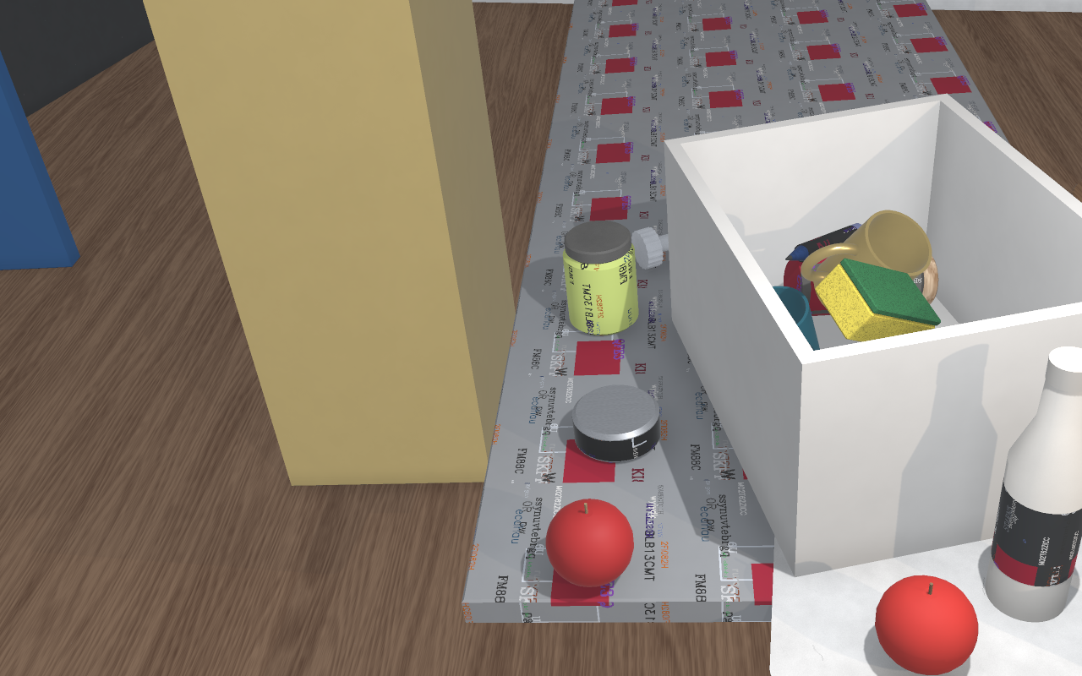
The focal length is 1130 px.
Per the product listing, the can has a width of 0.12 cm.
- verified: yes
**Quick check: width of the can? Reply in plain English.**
0.12 cm can't be right. It looks like about 8.3 cm.

